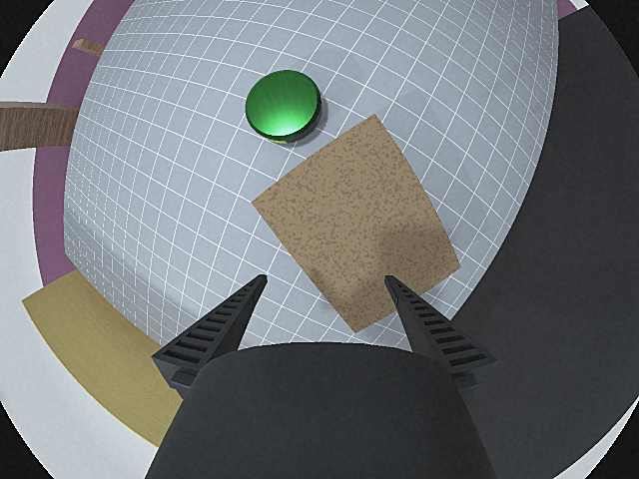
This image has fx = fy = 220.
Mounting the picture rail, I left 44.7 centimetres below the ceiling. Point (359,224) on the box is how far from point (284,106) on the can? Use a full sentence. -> The vector from point (284,106) on the can to point (359,224) on the box has a length of 15 centimetres.
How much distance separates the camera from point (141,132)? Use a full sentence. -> The camera is separated from point (141,132) by 24.5 centimetres.
